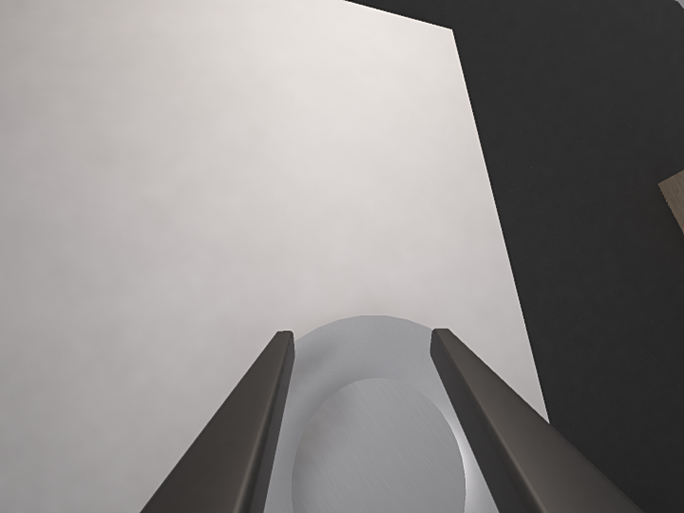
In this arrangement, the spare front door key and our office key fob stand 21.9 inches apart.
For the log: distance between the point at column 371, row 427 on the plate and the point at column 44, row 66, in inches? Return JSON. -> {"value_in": 17.4}
